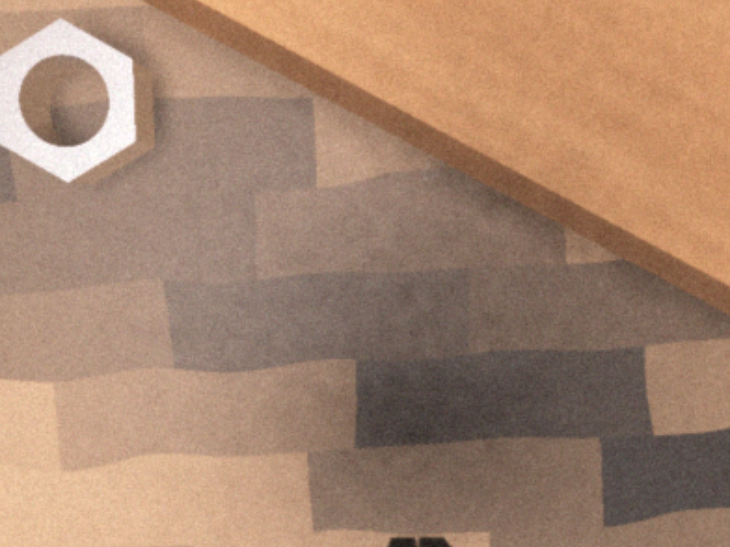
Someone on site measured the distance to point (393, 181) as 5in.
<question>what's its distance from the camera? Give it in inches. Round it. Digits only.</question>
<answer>5</answer>
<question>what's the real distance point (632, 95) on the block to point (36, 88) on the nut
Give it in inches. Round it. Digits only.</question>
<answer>4</answer>
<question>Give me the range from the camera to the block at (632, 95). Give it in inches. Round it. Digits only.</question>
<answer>4</answer>
